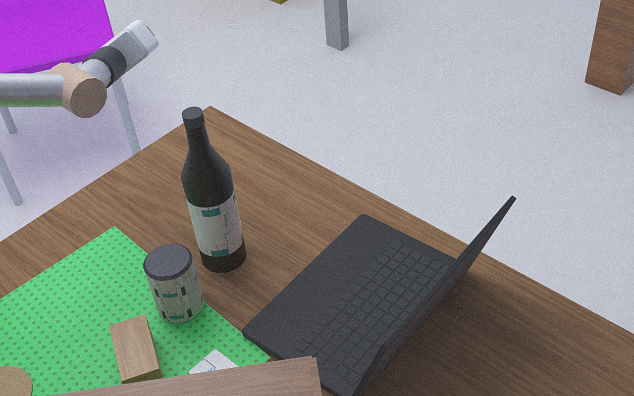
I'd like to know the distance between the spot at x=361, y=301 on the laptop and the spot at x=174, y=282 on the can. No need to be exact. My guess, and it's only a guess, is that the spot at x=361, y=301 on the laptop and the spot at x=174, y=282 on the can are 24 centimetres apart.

29 centimetres

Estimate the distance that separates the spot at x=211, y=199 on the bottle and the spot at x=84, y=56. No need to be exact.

112 centimetres

